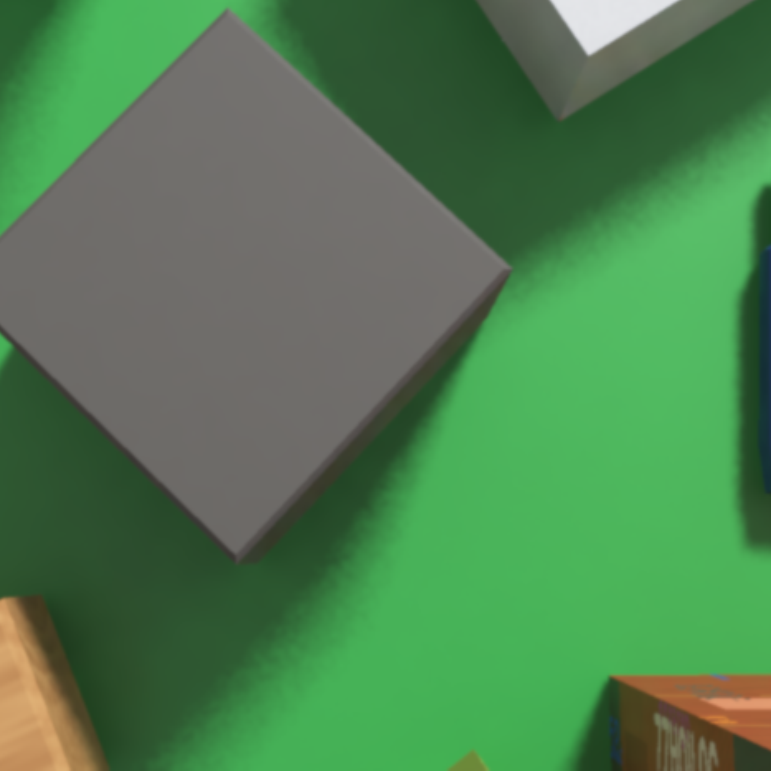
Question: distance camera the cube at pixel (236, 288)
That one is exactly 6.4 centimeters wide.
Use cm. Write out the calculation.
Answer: Real size ~ 6.4 cm (given)
Edges: (93, 142), (384, 427)
Size in pixels = sqrt((384 - 93)**2 + (427 - 142)**2) = 407 px
Focal length ~ 1860 px
Distance = focal length * real size / size in pixels = 1860 * 6.4 / 407 = 29.2 cm
